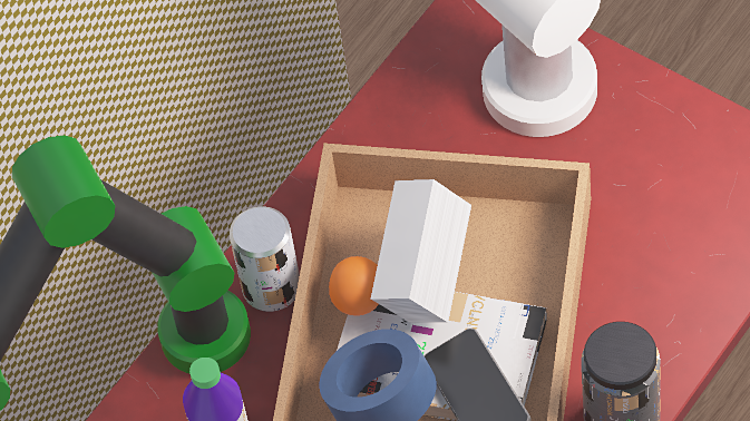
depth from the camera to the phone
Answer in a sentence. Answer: The distance between the lens and the phone is 3.16 m.
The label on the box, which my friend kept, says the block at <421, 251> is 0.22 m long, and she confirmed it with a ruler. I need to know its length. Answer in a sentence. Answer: The longest visible dimension of the block at <421, 251> is 0.22 m.
